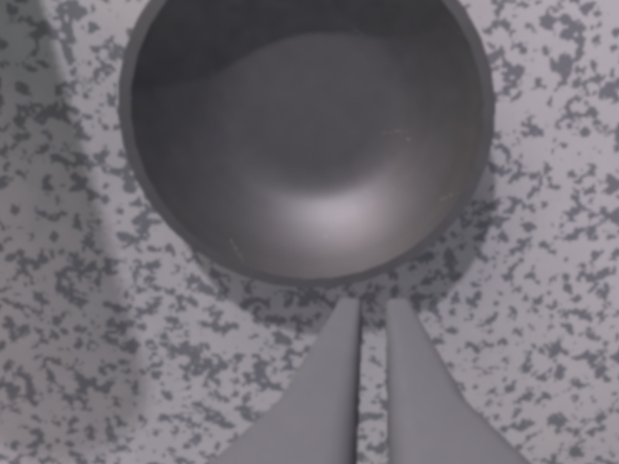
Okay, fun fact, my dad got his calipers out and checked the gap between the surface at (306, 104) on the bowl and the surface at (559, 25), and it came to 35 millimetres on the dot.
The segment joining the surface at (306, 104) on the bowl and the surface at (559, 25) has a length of 35 millimetres.
